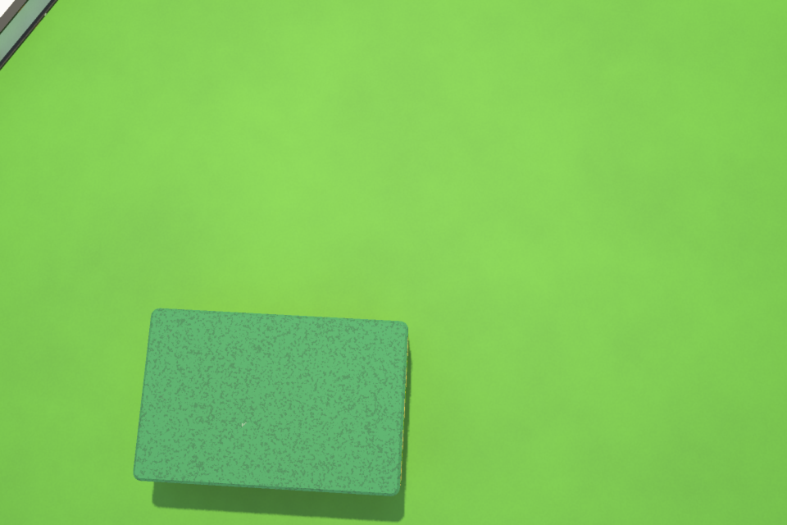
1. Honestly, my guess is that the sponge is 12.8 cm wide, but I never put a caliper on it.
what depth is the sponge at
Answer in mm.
276 mm
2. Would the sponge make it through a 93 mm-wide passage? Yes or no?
Yes
